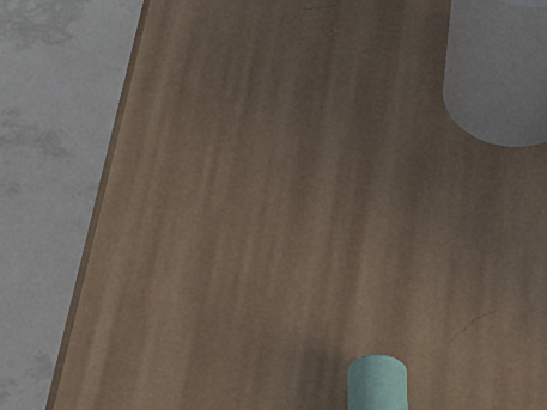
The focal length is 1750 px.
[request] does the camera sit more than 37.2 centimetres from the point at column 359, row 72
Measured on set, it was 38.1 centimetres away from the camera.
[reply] yes
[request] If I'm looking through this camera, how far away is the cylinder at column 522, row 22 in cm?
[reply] 33.8 centimetres
